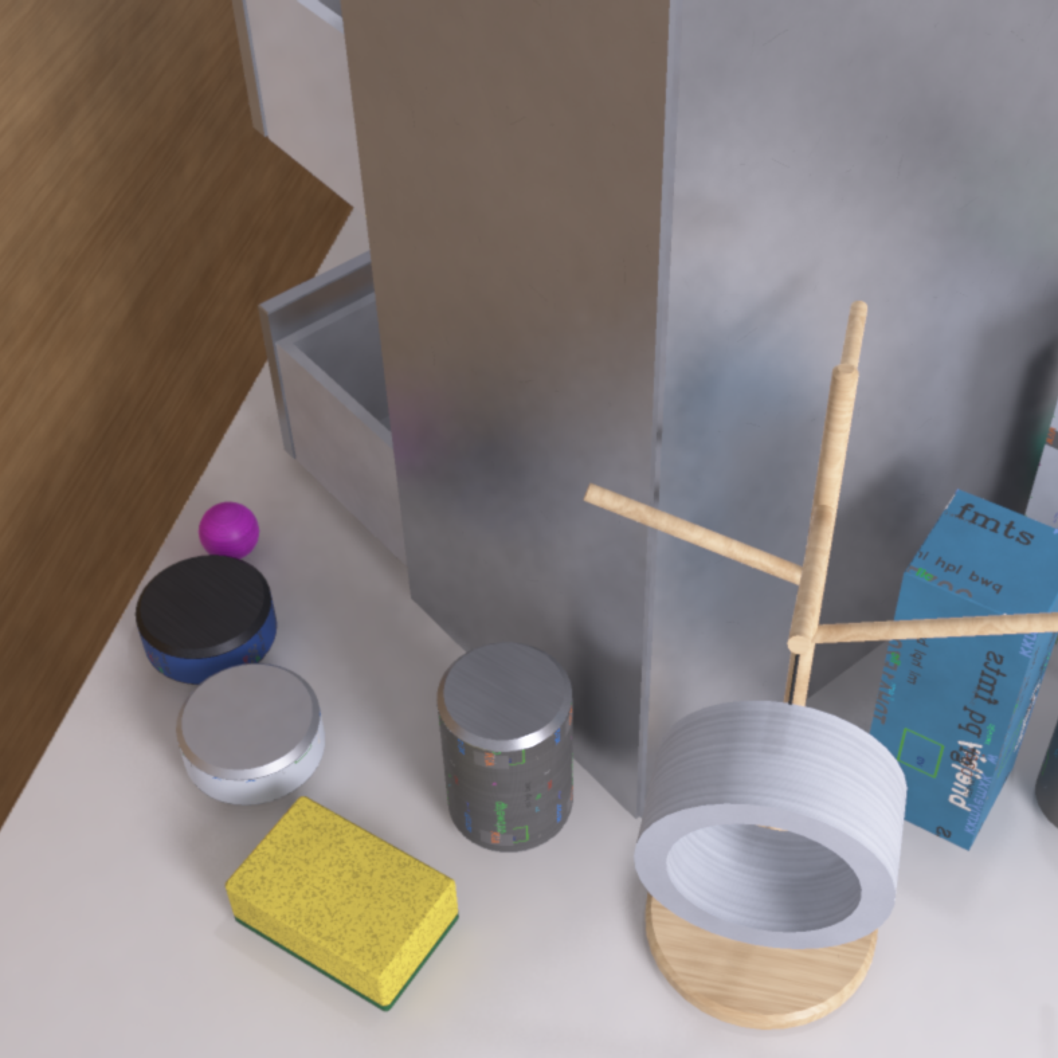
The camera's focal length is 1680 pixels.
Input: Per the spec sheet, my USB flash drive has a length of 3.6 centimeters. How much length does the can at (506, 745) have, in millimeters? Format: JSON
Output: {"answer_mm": 124}
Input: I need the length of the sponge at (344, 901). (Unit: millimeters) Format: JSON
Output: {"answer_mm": 114}
